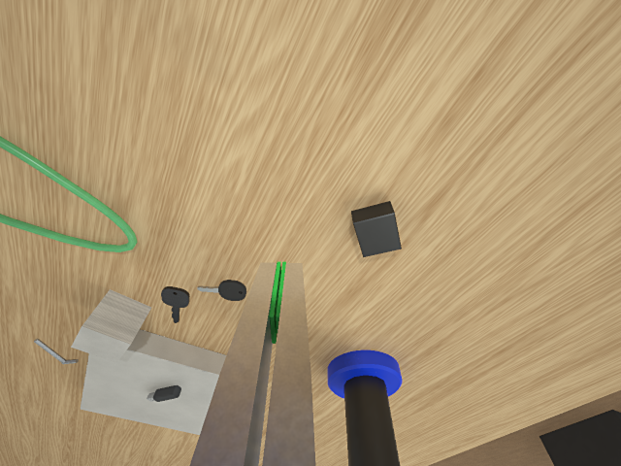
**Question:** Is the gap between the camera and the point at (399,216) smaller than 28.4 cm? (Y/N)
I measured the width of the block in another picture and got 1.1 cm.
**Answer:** Y

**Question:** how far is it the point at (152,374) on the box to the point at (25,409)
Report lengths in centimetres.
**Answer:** 32.9 cm

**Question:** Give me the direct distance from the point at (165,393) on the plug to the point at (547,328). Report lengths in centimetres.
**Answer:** 43.5 cm

